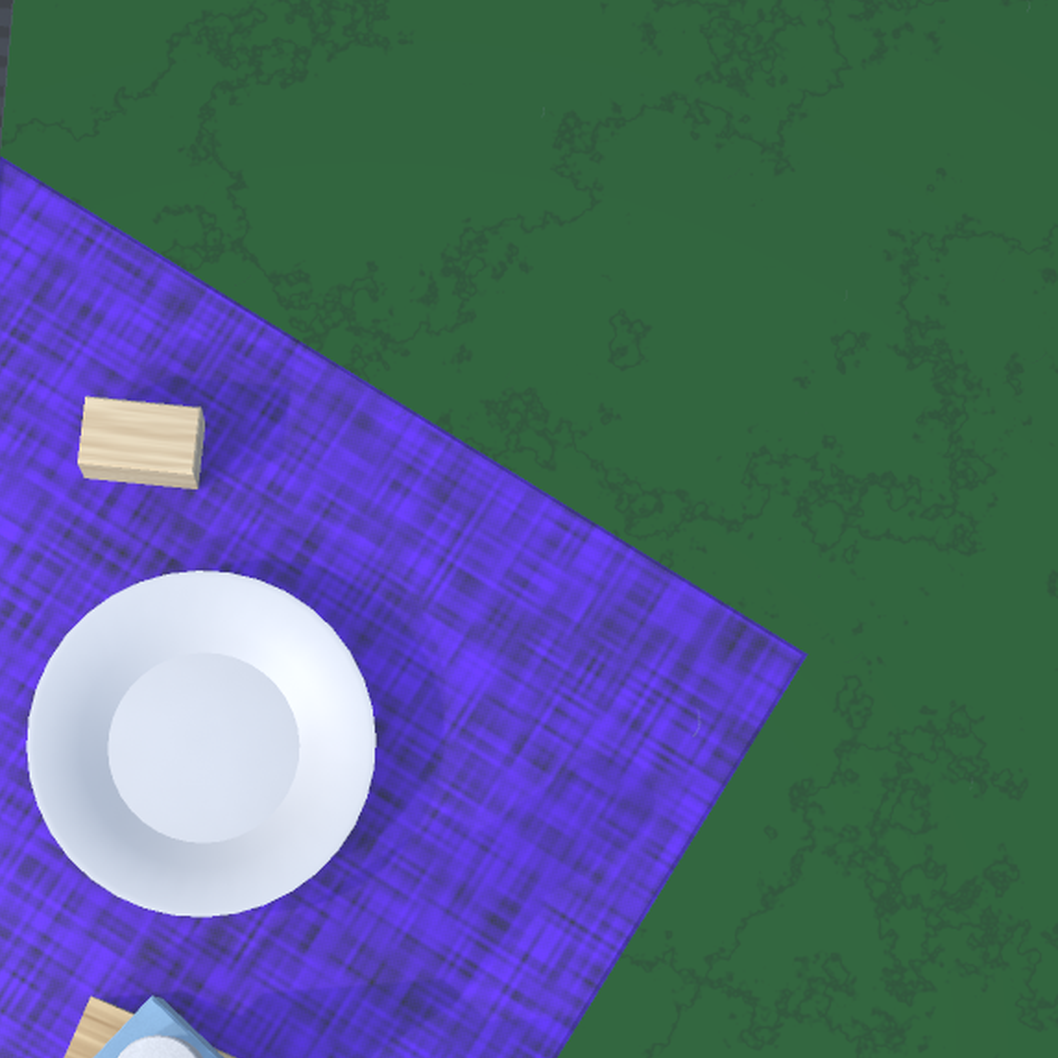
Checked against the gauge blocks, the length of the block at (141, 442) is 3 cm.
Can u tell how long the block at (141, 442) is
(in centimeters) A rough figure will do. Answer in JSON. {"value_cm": 3}
